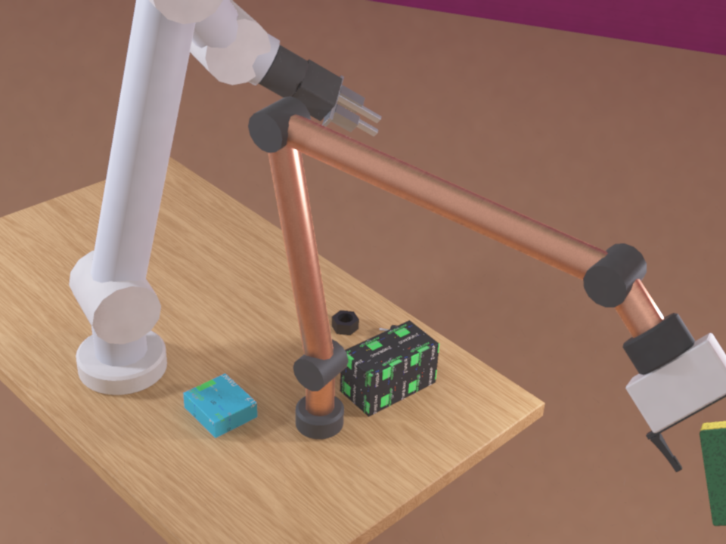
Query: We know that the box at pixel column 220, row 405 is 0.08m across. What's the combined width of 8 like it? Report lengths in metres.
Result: 0.64m
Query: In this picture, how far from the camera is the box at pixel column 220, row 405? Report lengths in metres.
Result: around 1.55m
